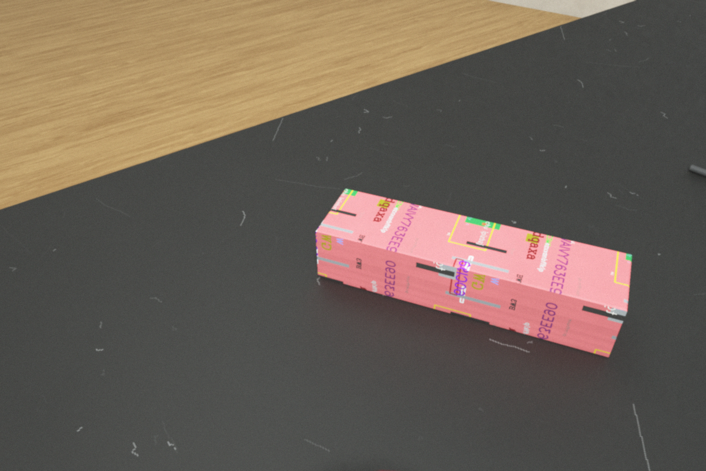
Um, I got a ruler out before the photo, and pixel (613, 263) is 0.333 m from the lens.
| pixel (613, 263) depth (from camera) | 0.333 m |
